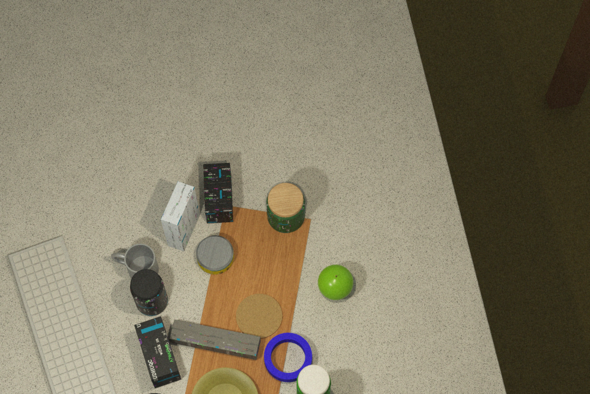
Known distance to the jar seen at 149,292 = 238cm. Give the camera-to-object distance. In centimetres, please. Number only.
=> 238
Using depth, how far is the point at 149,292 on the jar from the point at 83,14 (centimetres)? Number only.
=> 72
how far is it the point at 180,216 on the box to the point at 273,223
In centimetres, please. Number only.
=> 21
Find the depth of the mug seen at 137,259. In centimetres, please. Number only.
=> 252
